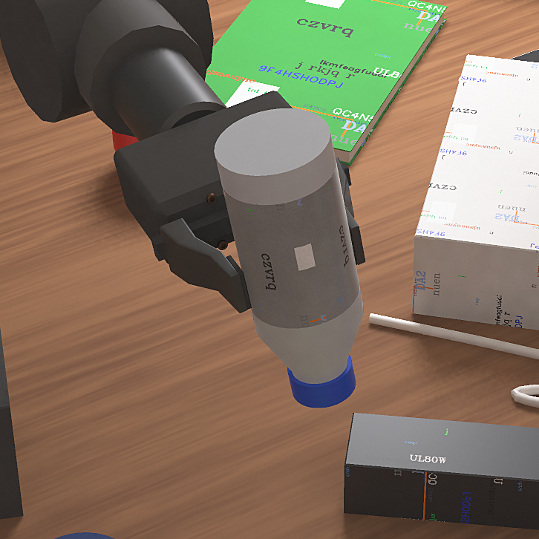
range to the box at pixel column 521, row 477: 44.1 inches.
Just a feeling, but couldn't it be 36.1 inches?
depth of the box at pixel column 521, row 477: 44.1 inches.
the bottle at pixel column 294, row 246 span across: 1.9 inches.
